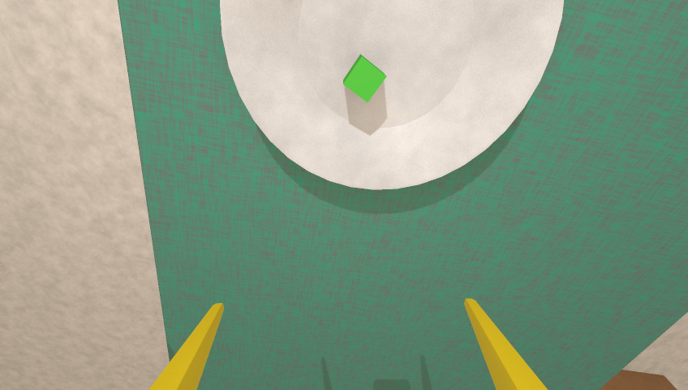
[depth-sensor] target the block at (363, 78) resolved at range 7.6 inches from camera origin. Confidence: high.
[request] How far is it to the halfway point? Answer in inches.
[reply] 3.8 inches
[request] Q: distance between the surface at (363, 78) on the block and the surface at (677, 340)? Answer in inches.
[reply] 105.8 inches
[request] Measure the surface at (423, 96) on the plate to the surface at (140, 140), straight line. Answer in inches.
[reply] 9 inches
